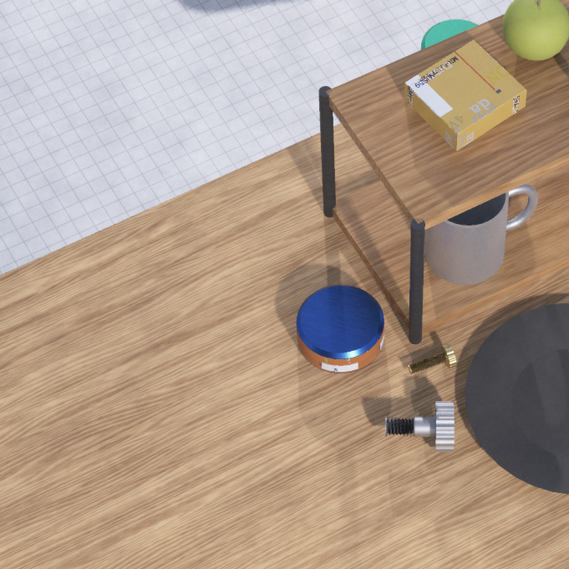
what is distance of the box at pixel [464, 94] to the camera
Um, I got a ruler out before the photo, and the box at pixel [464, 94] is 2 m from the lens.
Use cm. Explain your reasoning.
Depth = 200.0 cm (your figure)
Answer: 200.0 cm
